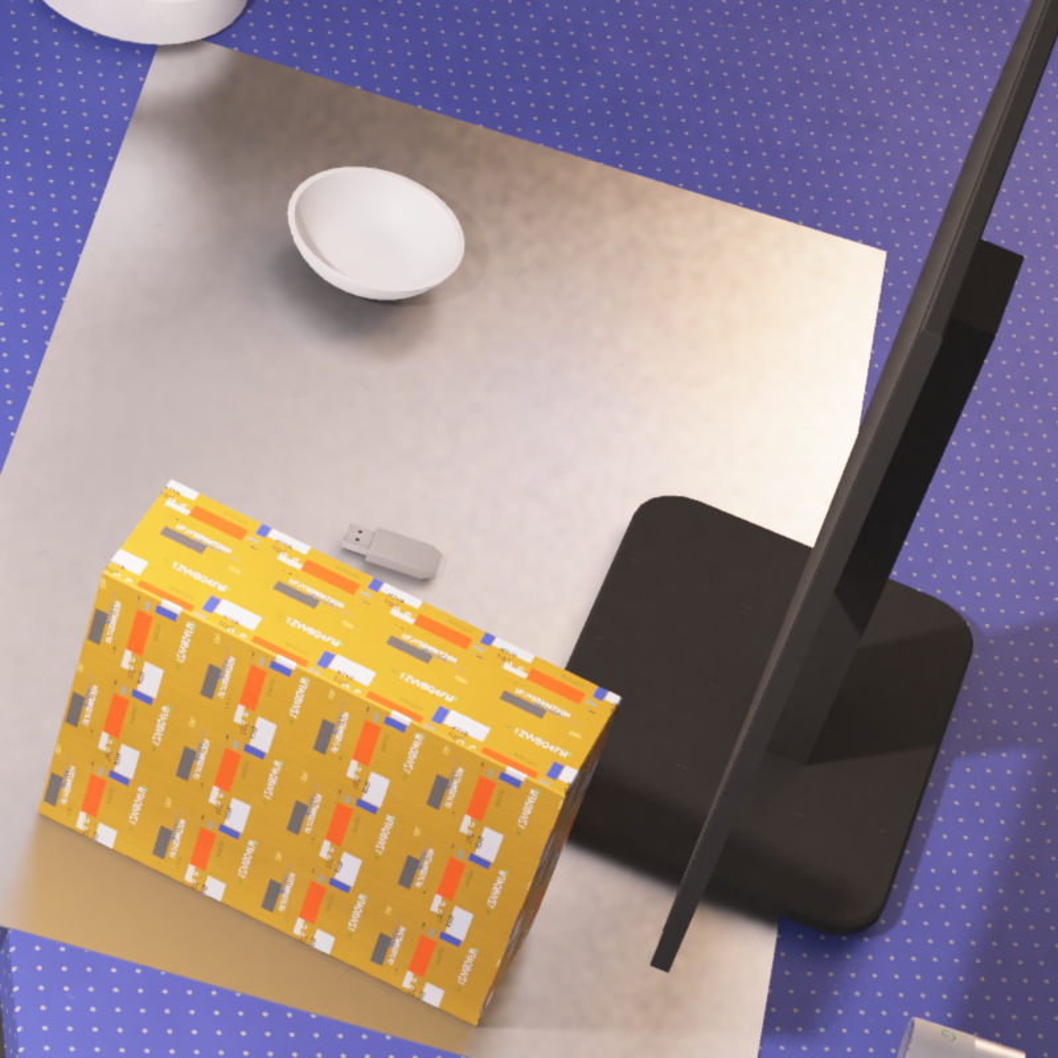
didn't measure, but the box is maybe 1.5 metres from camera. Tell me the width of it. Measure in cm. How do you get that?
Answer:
Distance from the camera ≈ 181.3 cm
Opposite edges: (84, 637), (556, 865)
Apparent size = √((556 - 84)² + (865 - 637)²) = 524 px
Focal length ≈ 4520 px
Physical size = distance from the camera × apparent size / focal length = 181.3 × 524 / 4520 = 21.0 cm
